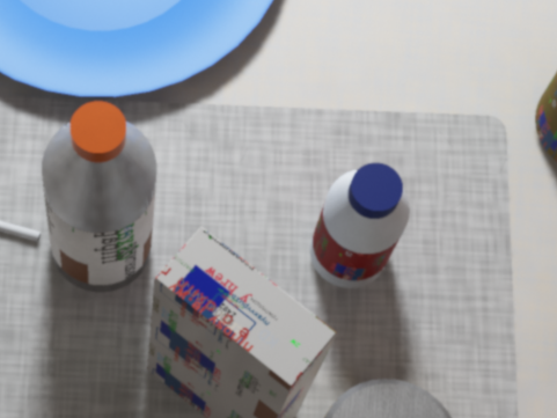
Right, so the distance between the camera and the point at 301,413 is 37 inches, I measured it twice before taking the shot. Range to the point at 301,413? 37 inches
